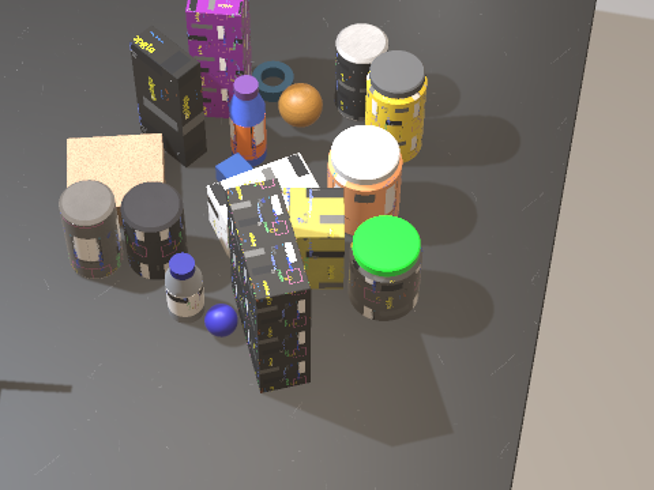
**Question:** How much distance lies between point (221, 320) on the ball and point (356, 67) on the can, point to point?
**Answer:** About 0.37 m.

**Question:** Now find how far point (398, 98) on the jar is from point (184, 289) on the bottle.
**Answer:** About 0.35 m.

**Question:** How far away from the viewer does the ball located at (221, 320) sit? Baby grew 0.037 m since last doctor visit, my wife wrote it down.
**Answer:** About 2.07 m.

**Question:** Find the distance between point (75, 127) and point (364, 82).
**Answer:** About 0.38 m.

